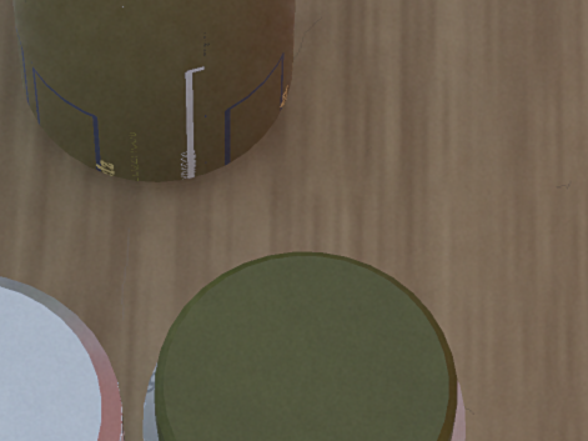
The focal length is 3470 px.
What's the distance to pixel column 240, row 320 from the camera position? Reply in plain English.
Somewhere near 29.1 inches.
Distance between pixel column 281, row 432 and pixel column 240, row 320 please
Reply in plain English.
~1.1 inches
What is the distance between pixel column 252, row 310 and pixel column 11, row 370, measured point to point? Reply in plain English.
My estimate is 2.4 inches.
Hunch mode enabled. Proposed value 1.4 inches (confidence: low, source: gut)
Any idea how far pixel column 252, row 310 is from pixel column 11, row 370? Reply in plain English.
About 2.4 inches, straight-line.
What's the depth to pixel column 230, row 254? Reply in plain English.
Roughly 33.6 inches from the viewpoint.
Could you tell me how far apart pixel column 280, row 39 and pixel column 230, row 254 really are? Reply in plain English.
~2.3 inches
